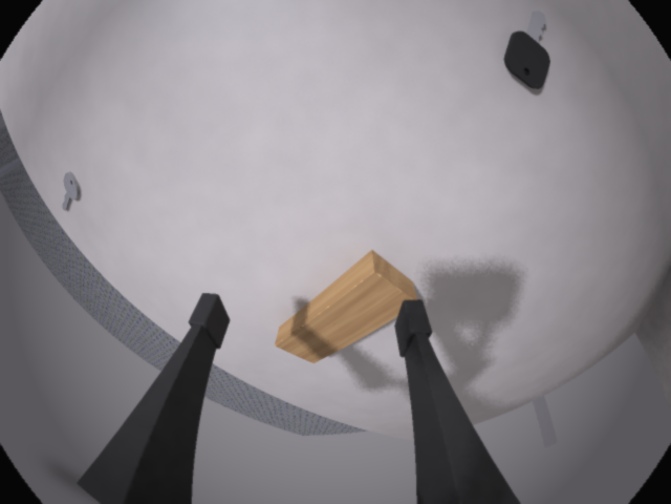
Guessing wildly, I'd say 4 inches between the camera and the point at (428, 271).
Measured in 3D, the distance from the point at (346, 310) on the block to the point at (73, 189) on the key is 9 inches.
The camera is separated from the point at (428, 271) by 5 inches.
